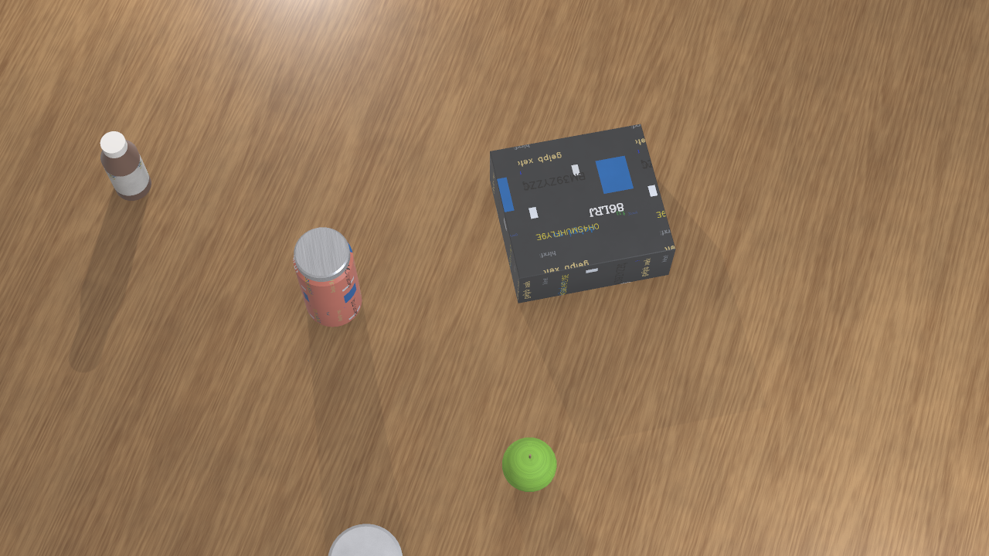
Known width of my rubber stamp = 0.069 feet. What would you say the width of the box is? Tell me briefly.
0.6 feet or so.
